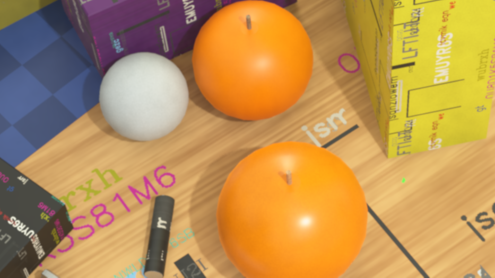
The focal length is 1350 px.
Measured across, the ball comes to 4.7 cm.
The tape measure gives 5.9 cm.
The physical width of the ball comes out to 5.9 cm.
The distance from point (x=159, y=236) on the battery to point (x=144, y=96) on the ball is 9.3 cm.
